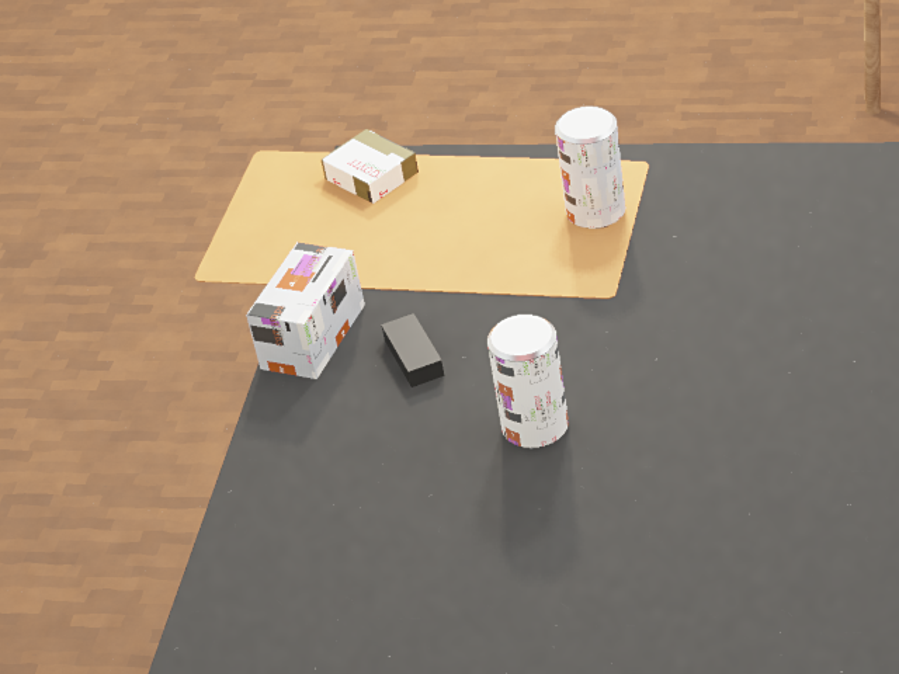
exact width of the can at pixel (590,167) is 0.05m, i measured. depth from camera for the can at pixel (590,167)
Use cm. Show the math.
Actual size = 5.0 cm (from the question)
Endpoints: (560, 171), (620, 164)
Size in pixels = √((620 - 560)² + (171 - 164)²) = 60 px
Focal length ≈ 2120 px
Depth = focal length · actual size / size in pixels = 2120 · 5.0 / 60 = 176.7 cm
